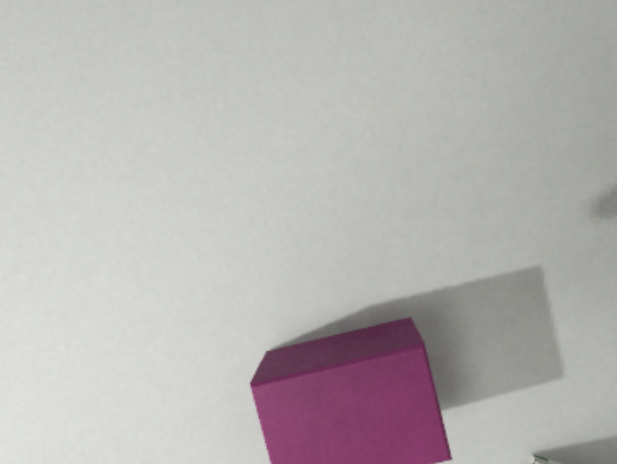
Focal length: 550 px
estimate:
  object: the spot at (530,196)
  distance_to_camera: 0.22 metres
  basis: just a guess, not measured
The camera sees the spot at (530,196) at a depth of 0.26 metres.
